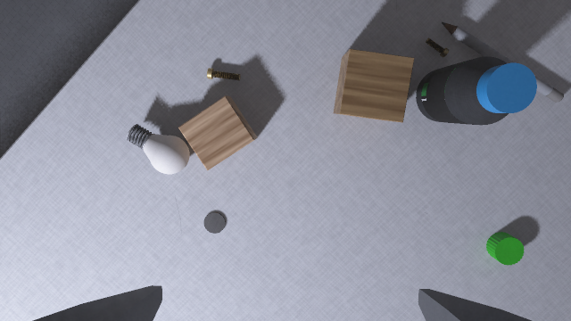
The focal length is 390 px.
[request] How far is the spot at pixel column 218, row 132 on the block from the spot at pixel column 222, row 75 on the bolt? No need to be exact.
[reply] about 5 centimeters
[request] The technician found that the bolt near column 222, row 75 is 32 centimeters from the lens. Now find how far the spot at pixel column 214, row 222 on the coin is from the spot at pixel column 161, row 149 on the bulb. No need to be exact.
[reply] about 8 centimeters
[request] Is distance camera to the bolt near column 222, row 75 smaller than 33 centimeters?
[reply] yes
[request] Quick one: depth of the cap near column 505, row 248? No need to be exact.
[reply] about 33 centimeters
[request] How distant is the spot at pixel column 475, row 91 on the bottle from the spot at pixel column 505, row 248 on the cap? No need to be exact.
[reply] about 16 centimeters
